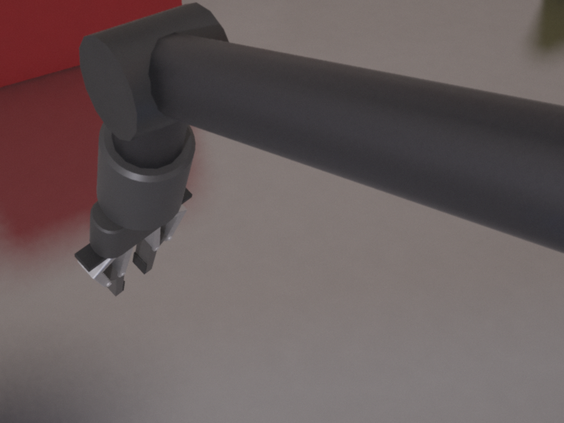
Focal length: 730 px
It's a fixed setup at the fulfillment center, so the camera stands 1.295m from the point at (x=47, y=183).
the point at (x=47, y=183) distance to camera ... 1.295m.
